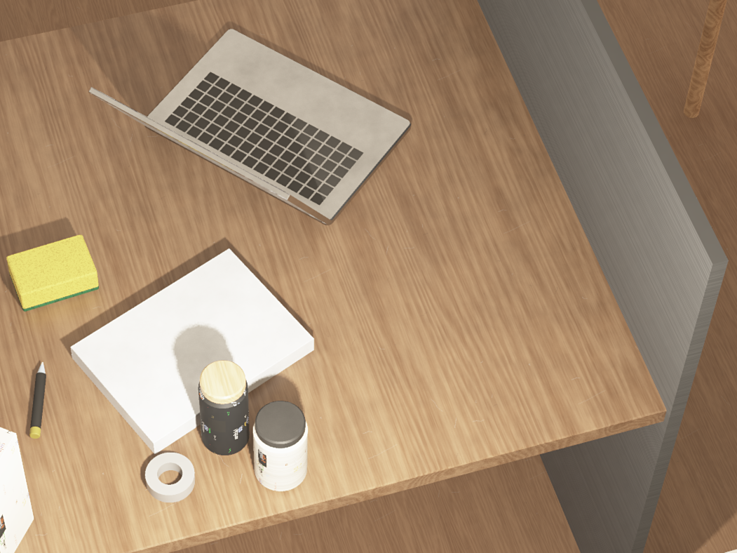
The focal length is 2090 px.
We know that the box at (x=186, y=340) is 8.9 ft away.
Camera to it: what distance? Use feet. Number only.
8.9
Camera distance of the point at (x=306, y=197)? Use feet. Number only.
9.4
